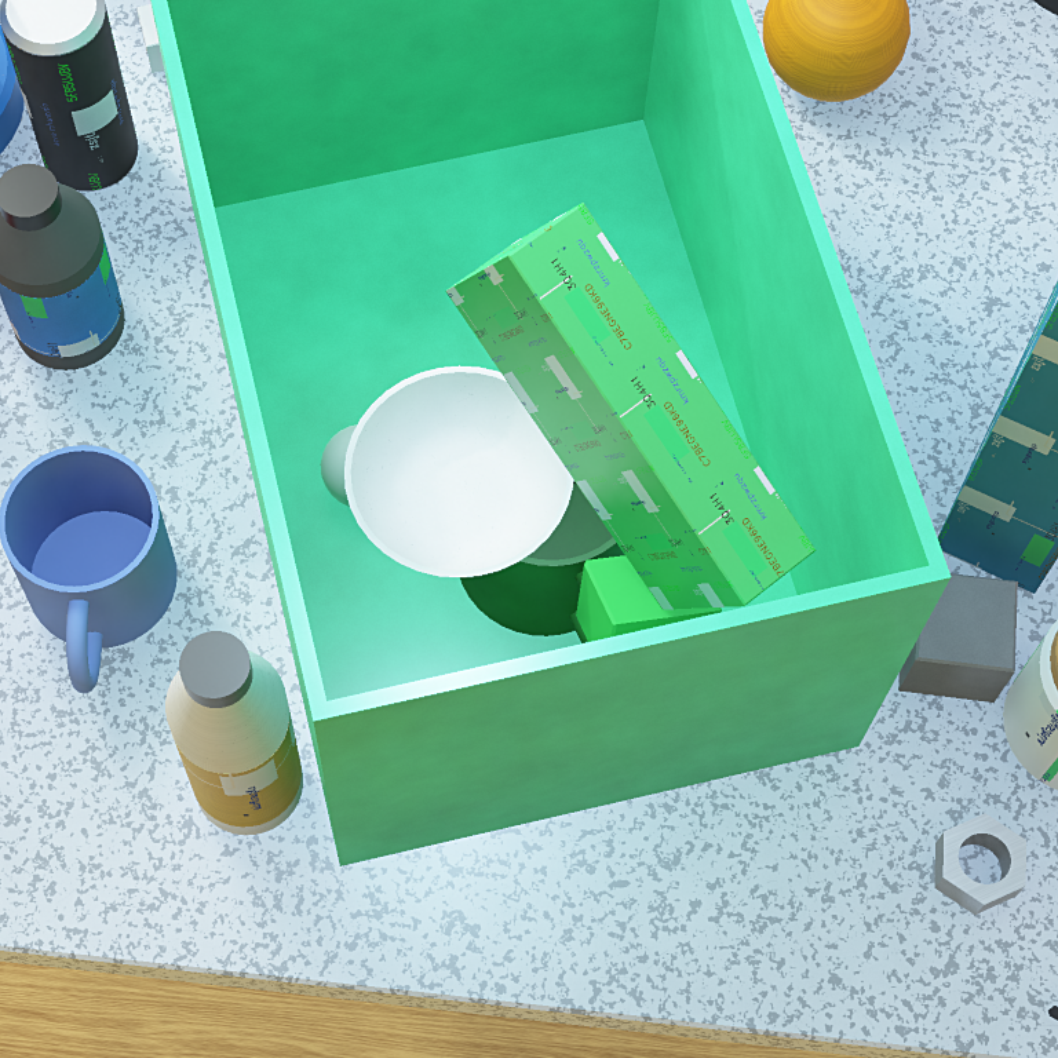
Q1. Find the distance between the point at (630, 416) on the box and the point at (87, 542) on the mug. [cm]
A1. 35.6 cm

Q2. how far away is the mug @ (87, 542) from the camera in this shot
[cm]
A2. 113.1 cm

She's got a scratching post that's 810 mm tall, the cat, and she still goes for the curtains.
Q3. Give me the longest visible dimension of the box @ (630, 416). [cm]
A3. 17.2 cm

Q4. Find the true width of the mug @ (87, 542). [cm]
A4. 7.3 cm

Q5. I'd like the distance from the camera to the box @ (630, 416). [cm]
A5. 88.7 cm

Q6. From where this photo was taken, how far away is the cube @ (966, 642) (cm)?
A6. 105.8 cm

